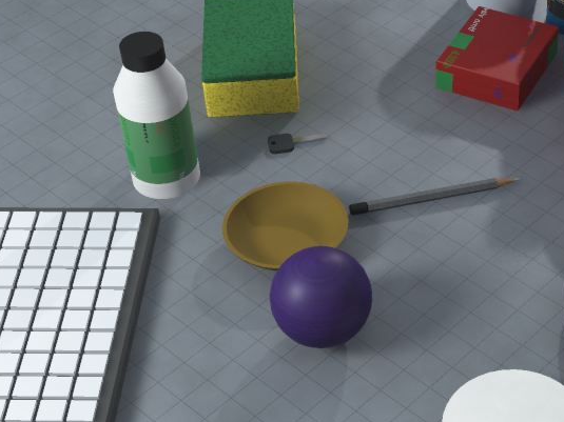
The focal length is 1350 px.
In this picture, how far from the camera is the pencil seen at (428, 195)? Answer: 38.6 in
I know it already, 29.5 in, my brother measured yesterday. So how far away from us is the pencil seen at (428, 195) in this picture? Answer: 29.5 in
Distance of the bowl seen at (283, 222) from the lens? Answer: 29.4 in
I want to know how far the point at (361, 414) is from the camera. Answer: 25.5 in
